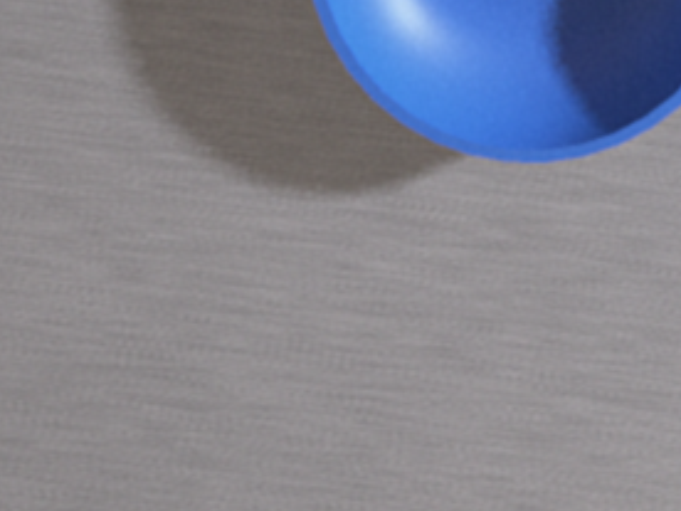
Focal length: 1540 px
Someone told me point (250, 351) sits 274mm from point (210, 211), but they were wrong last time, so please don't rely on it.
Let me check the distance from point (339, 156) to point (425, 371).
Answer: 62mm
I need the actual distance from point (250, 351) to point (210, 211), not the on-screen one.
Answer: 39mm
